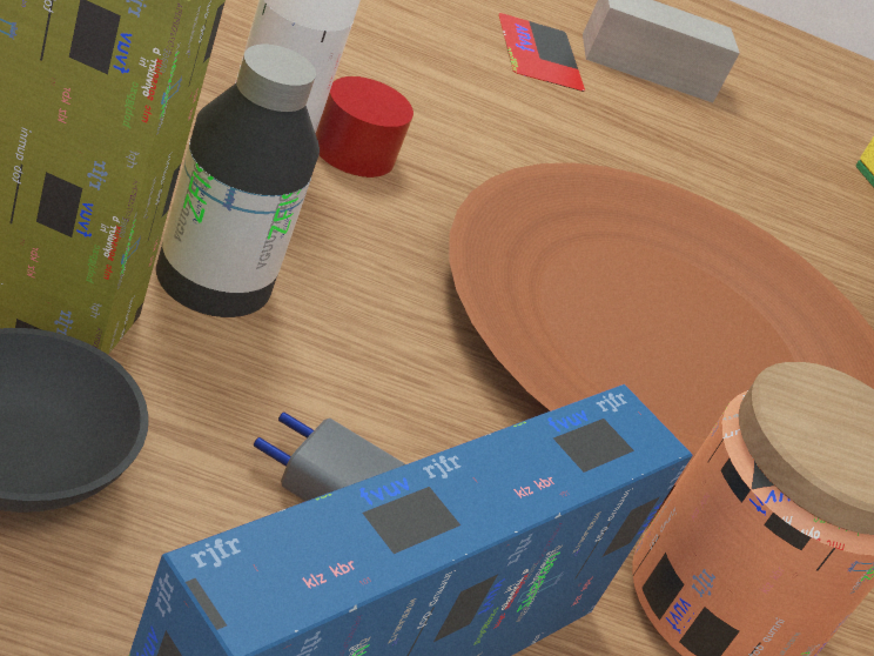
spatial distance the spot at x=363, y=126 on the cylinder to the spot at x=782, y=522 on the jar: 12.8 inches
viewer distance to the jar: 18 inches
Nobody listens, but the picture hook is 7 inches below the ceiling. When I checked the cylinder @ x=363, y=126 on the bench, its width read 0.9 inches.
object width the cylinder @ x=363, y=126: 0.9 inches
